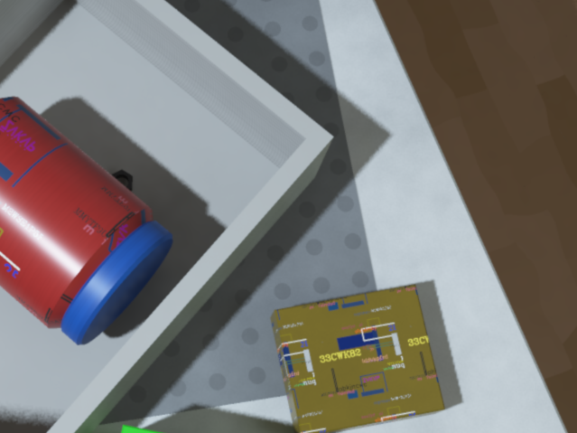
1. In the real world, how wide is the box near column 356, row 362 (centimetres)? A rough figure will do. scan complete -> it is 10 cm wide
10 cm
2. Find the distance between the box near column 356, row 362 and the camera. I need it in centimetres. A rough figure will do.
The camera is 78 cm from the box near column 356, row 362.
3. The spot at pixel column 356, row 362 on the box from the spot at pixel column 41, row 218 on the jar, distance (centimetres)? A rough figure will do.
It comes to 23 cm.
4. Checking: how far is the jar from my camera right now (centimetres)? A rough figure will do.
72 cm.
